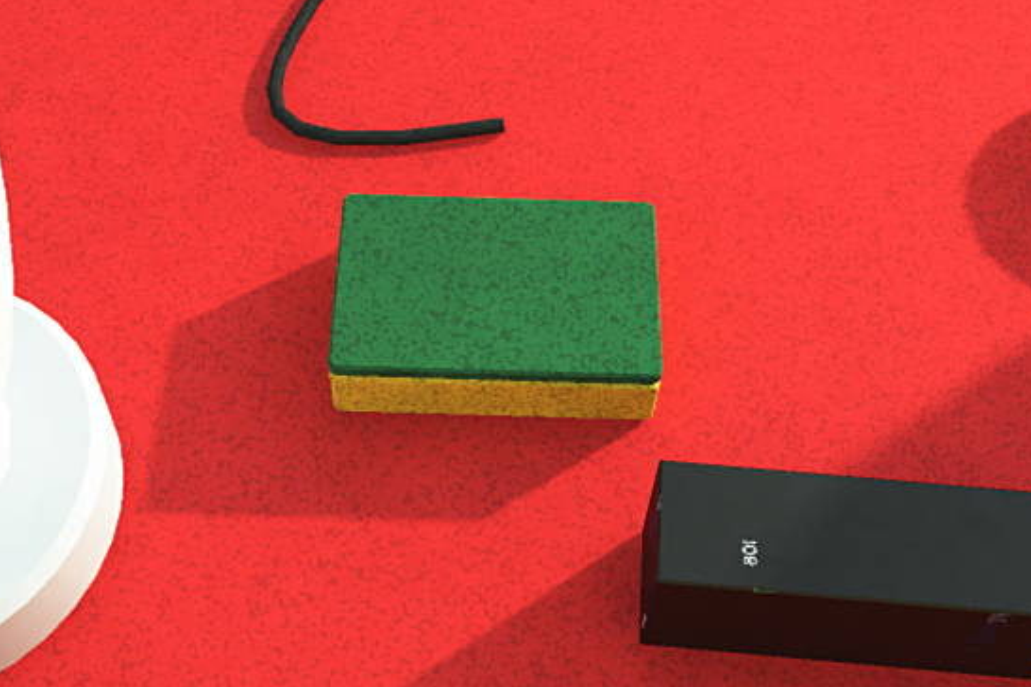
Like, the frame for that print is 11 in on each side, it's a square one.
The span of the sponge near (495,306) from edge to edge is 3 in.
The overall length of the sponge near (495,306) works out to 4 in.
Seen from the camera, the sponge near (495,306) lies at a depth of 20 in.
